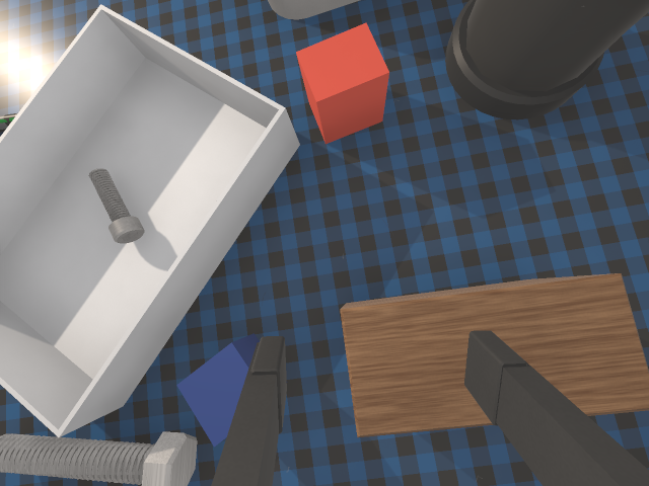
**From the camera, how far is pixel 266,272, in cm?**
around 21 centimeters

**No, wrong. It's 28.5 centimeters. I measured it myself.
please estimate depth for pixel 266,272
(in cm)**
28.5 centimeters

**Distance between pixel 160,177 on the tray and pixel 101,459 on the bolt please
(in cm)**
around 23.9 centimeters

